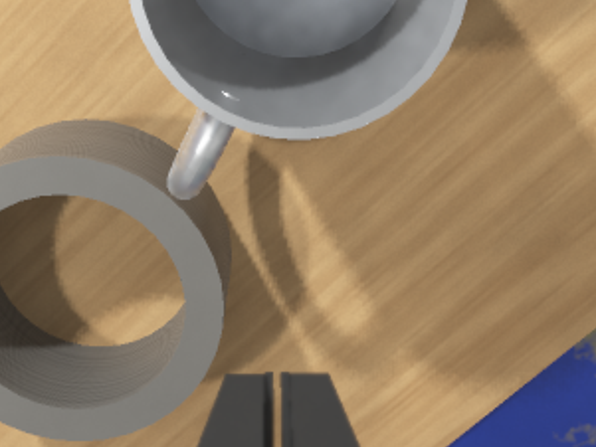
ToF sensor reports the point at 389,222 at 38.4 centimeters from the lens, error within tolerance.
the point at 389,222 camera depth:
38.4 centimeters
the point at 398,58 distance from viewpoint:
29.2 centimeters
